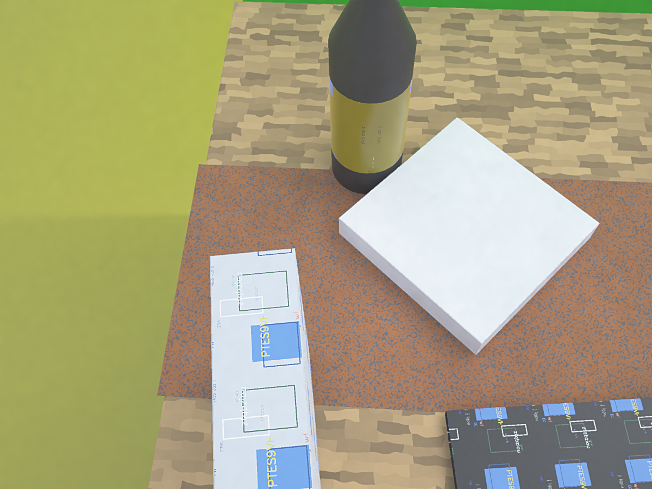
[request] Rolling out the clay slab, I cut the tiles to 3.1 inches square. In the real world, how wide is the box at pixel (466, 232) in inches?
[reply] 7.3
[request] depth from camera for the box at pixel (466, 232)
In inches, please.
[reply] 26.9
